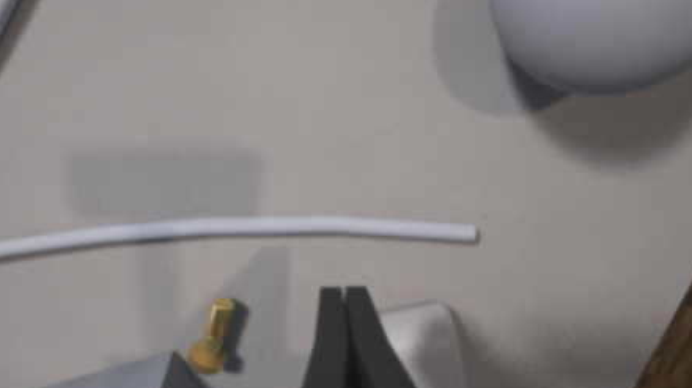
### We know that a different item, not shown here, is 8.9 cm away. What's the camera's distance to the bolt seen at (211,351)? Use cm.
about 20.6 cm

